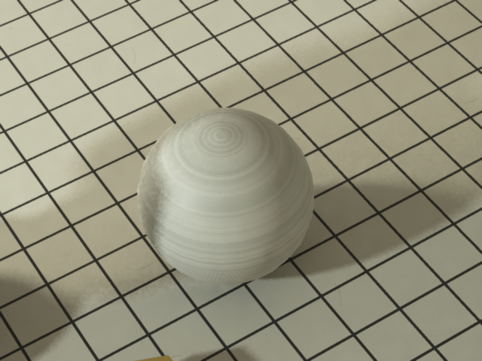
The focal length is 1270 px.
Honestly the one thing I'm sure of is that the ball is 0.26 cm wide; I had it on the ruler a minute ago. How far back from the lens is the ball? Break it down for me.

0.26 cm can't be right, so I'll go by the picture.
Real size ≈ 6.5 cm
Opposite edges: (163, 133), (288, 258)
Size in the image = sqrt((288 - 163)^2 + (258 - 133)^2) = 177 px
Distance from the camera = focal length * real size / size in the image = 1270 * 6.5 / 177 = 46.6 cm
